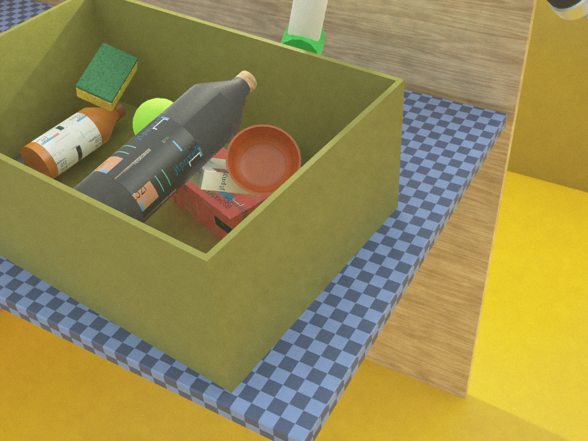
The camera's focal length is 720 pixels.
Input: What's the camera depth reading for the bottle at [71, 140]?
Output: about 111.6cm
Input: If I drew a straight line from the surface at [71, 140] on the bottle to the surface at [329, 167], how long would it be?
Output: about 46.7cm
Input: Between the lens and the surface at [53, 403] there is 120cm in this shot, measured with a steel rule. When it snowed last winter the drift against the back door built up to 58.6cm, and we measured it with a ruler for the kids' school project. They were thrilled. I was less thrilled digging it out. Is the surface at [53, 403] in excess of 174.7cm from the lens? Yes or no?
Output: no
